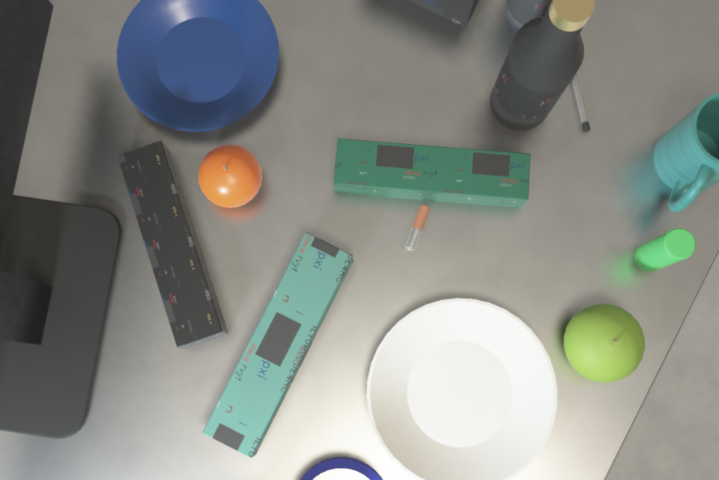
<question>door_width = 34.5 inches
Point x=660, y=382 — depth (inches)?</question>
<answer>64.7</answer>
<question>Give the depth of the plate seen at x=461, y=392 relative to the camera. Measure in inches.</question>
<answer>32.9</answer>
